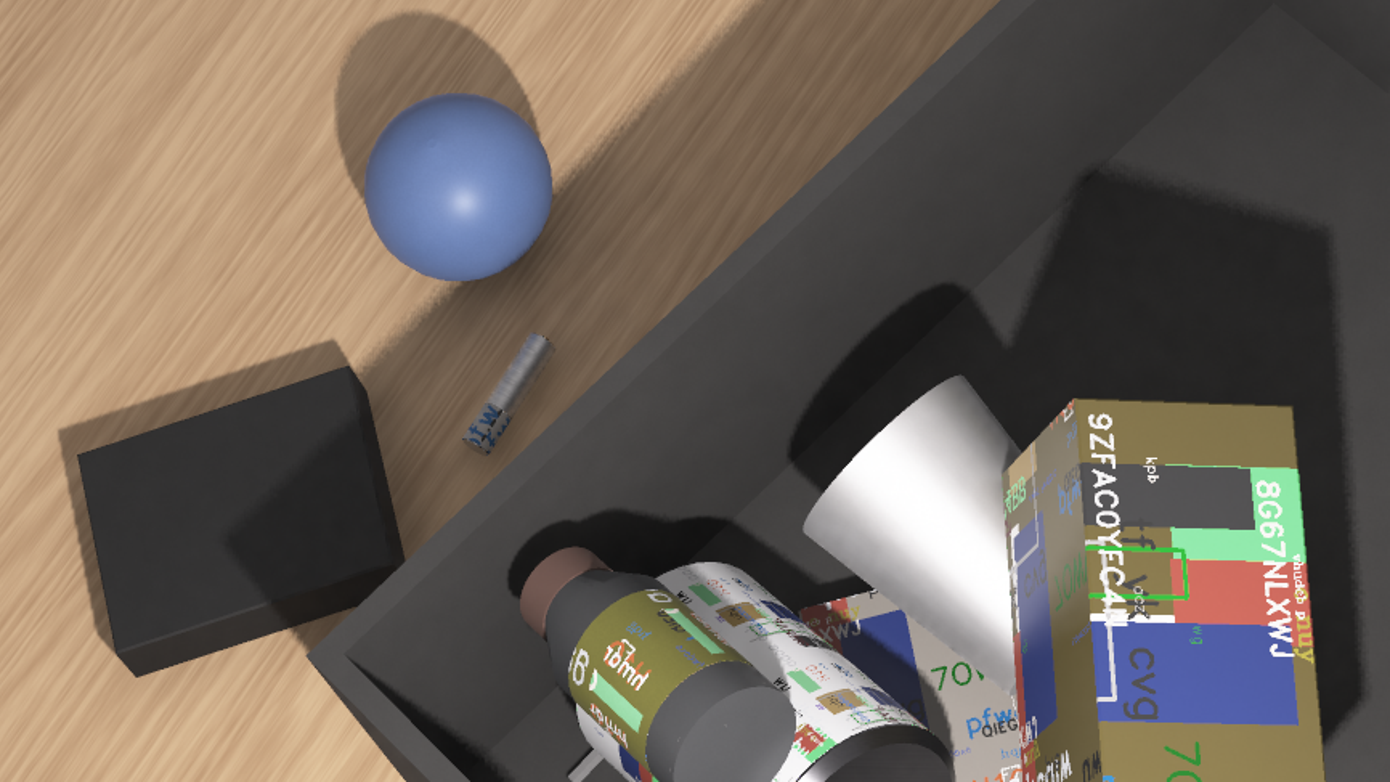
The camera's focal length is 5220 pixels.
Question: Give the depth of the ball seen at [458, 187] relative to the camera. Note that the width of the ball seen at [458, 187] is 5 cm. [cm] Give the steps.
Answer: Real size ~ 5.0 cm (from the question)
Opposite edges: (365, 187), (551, 187)
Apparent size = 551 - 365 = 186 px
Depth = focal length * real size / apparent size = 5220 * 5.0 / 186 = 140.3 cm
